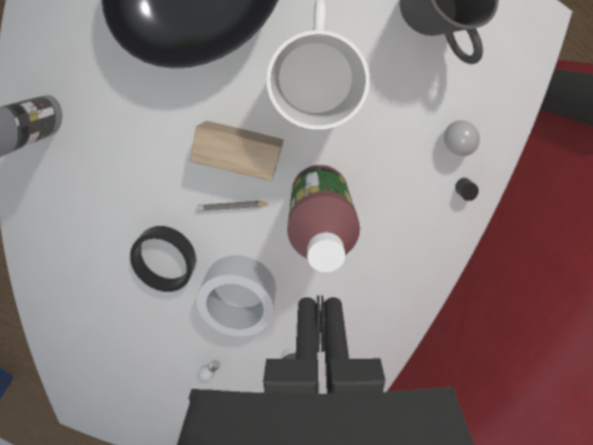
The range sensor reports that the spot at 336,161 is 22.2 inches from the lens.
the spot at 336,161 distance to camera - 22.2 inches.
